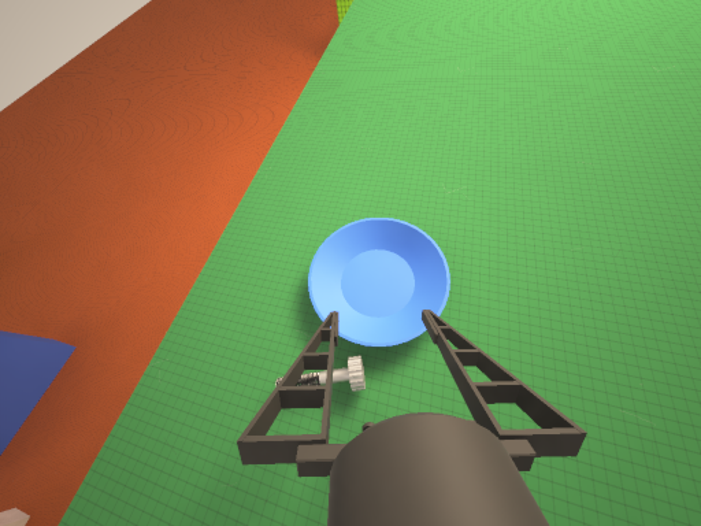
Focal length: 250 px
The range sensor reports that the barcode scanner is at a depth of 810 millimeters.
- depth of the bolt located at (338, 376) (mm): 222
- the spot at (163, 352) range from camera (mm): 273
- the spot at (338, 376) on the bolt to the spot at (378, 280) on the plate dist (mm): 106
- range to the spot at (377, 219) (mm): 291
